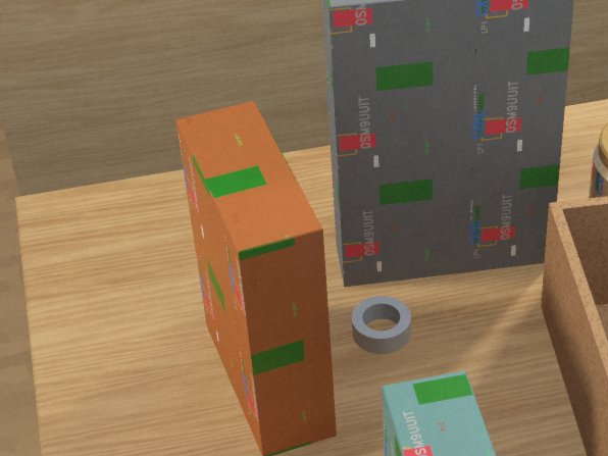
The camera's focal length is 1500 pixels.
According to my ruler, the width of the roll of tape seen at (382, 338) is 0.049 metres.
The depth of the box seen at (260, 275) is 1.049 metres.
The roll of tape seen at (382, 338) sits 1.252 metres from the camera.
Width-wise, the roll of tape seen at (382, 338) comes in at 0.049 metres.
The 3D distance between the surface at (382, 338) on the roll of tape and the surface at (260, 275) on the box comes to 0.224 metres.
